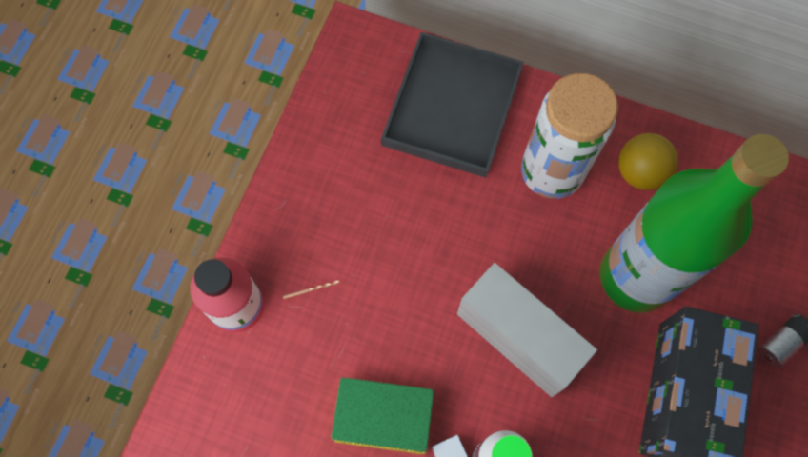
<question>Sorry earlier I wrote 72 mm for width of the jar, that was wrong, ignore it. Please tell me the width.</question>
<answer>62 mm.</answer>
